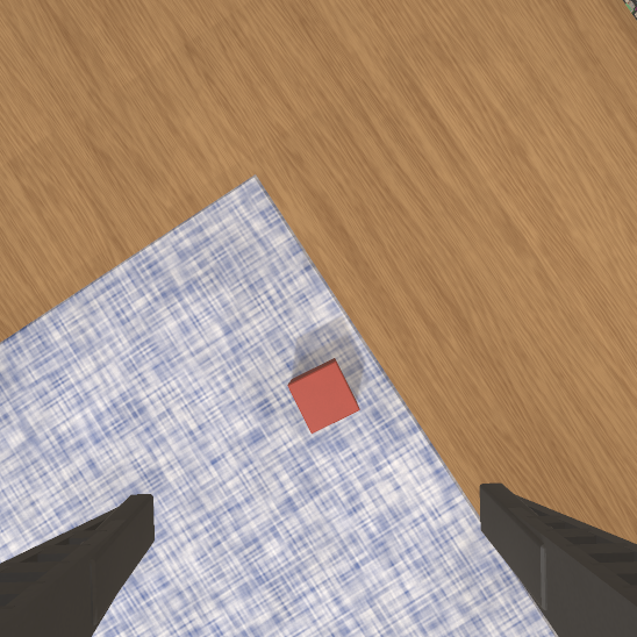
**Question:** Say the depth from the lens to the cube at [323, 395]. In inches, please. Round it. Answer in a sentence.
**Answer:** Seen from the camera, the cube at [323, 395] lies at a depth of 10 inches.

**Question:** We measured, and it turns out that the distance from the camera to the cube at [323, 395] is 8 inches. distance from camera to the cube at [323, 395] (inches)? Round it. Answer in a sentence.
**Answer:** The range from the camera to the cube at [323, 395] is 8 inches.

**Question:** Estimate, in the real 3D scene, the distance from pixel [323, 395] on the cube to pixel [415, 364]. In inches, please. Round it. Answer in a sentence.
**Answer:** A straight line from pixel [323, 395] on the cube to pixel [415, 364] would be 29 inches long.

